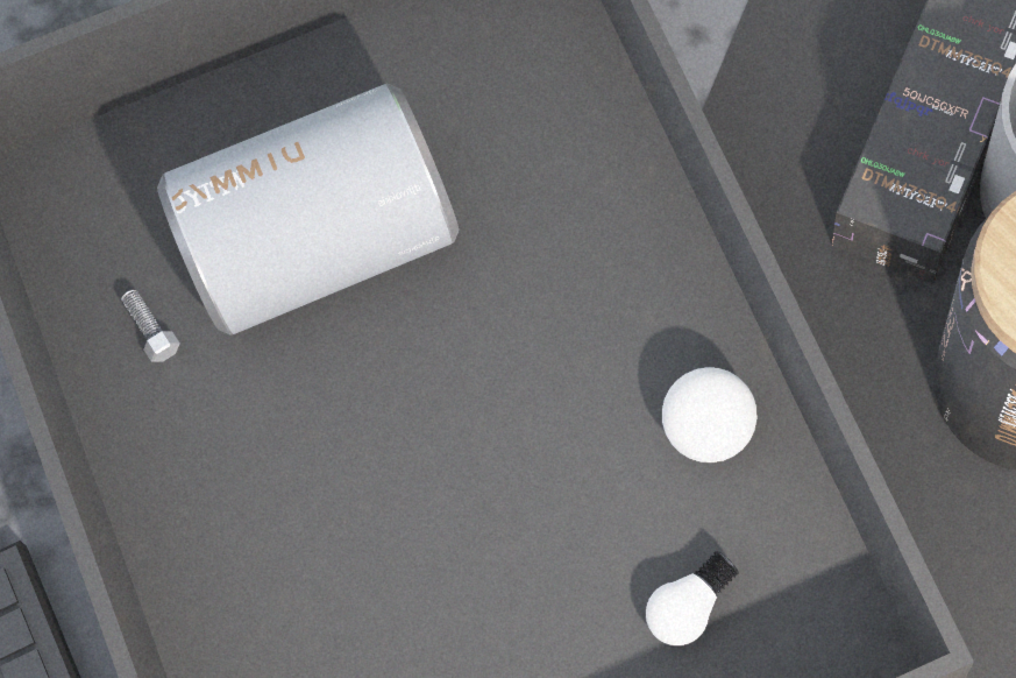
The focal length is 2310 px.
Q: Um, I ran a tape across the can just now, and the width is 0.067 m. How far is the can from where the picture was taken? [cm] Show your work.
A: Real size ≈ 6.7 cm (given)
Opposite edges: (274, 128), (341, 289)
Apparent size = √((341 − 274)² + (289 − 128)²) = 174 px
Depth = focal length × real size ÷ apparent size = 2310 × 6.7 ÷ 174 = 88.9 cm
